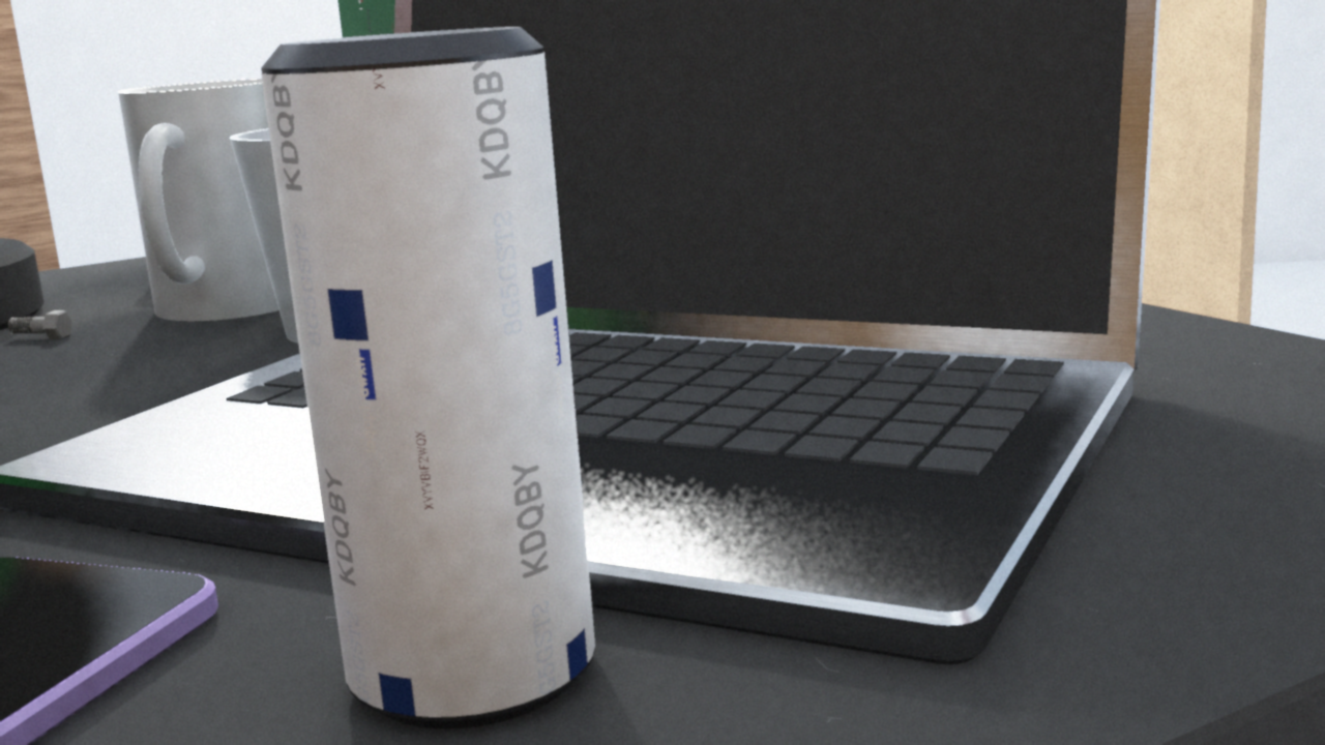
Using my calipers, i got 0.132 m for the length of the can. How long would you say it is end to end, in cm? 13.2
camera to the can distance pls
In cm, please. 25
